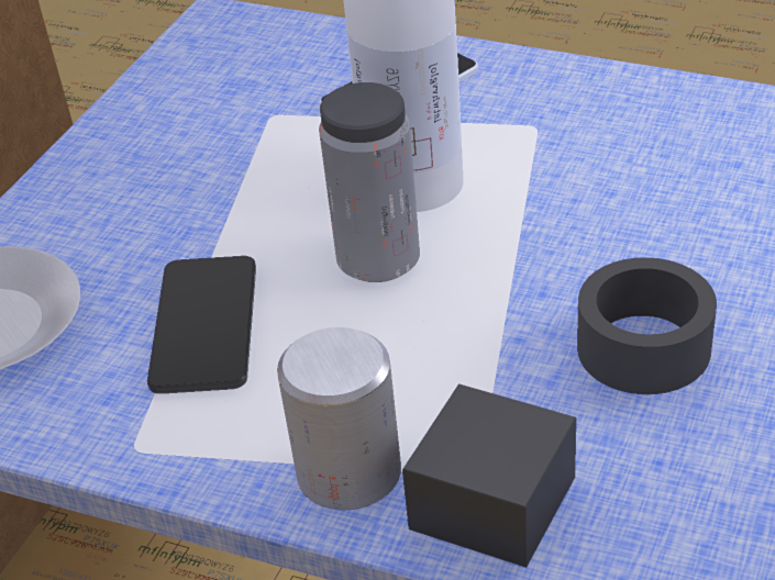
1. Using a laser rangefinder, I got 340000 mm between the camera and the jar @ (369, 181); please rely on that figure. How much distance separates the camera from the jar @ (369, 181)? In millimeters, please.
340000 mm can't be right. It looks like about 1063 mm.
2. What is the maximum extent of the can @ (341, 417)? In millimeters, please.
125 mm
